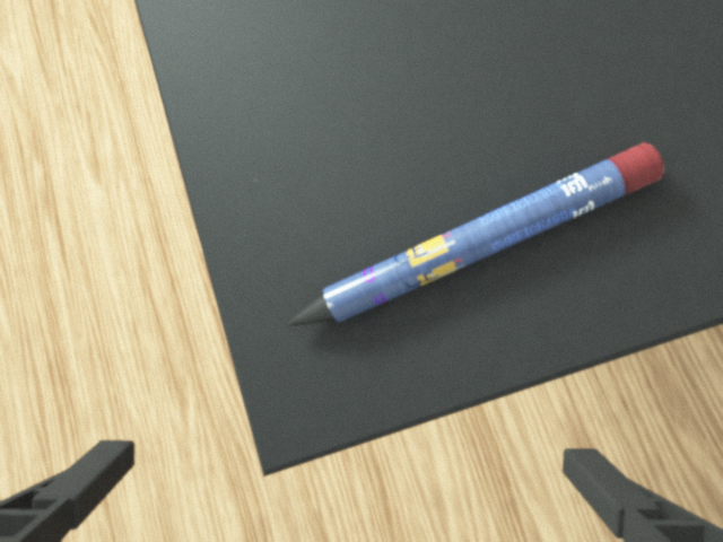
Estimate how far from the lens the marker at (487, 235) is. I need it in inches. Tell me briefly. 6.2 inches or so.
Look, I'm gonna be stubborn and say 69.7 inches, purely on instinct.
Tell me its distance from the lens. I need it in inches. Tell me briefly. Close to 6.2 inches.
